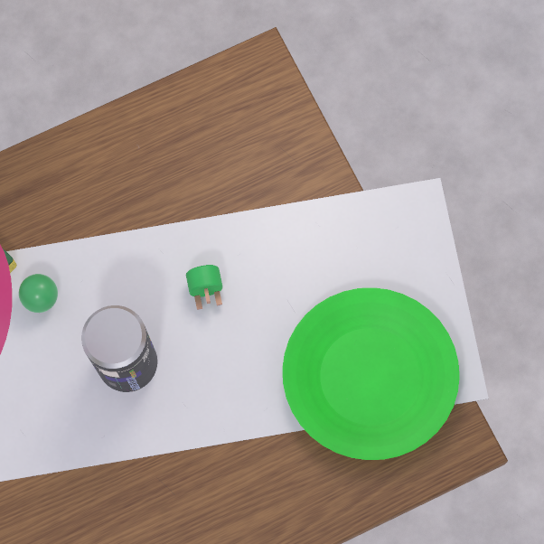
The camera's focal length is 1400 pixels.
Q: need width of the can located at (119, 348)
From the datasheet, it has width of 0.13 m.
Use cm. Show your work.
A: True span ≈ 13.0 cm (your figure)
No estimate is needed, so the answer is 13.0 cm.
